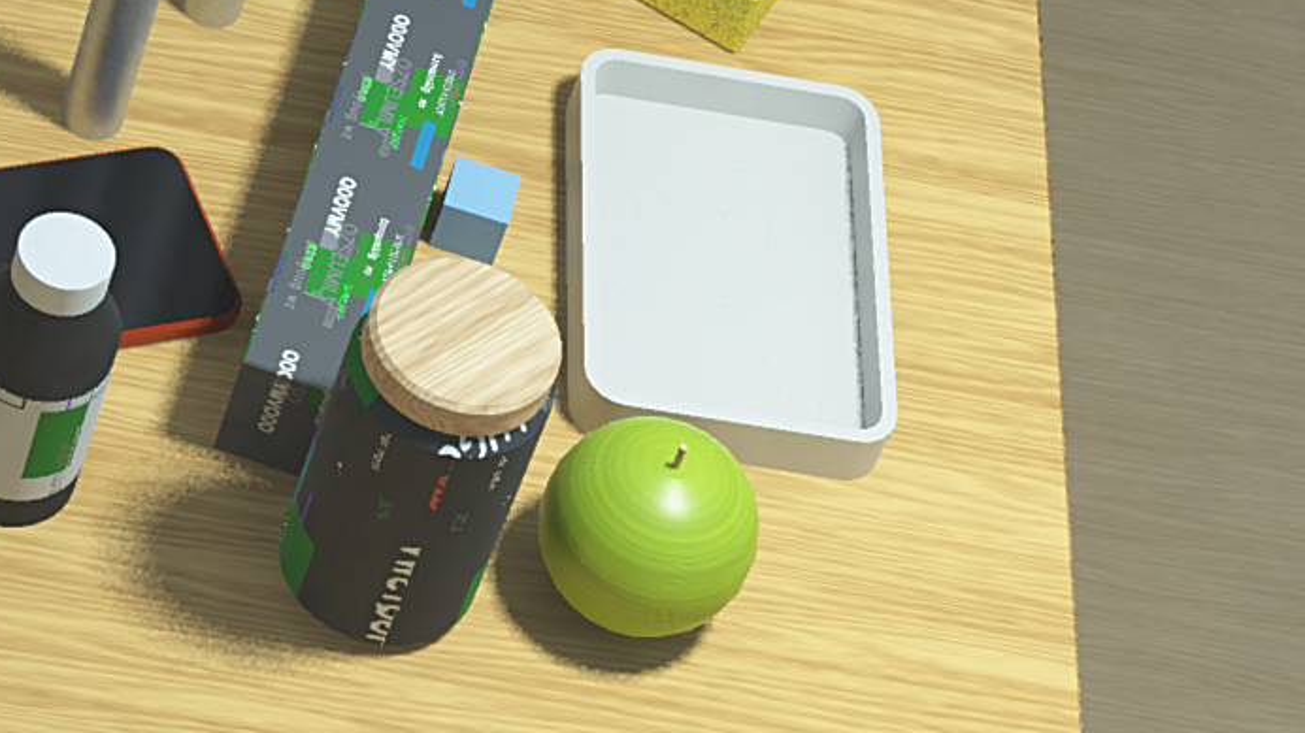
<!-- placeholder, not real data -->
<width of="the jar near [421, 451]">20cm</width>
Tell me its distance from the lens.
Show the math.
Real size ≈ 6.4 cm
Edge pixels: (322, 412), (516, 490)
Size in pixels = √((516 − 322)² + (490 − 412)²) = 209 px
Focal length ≈ 5490 px
Depth = focal length × real size ÷ size in pixels = 5490 × 6.4 ÷ 209 = 168.1 cm
